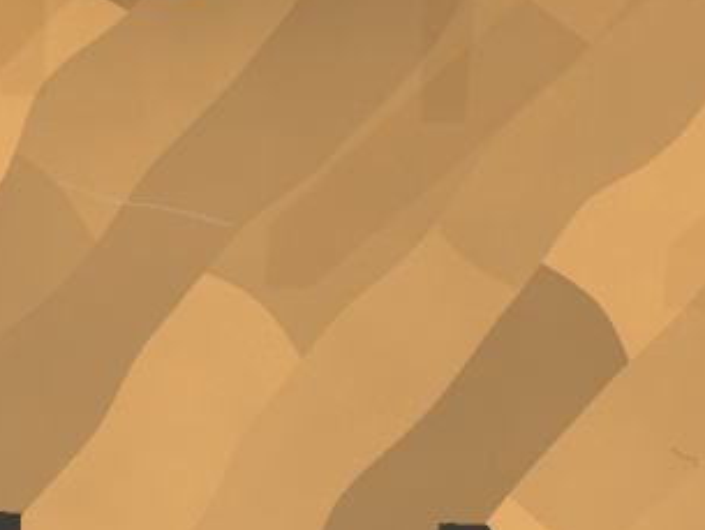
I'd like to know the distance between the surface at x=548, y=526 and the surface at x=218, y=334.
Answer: ~7.8 cm
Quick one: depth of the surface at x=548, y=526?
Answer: ~19.2 cm
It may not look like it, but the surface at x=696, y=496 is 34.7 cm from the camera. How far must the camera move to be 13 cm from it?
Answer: 21.7 cm
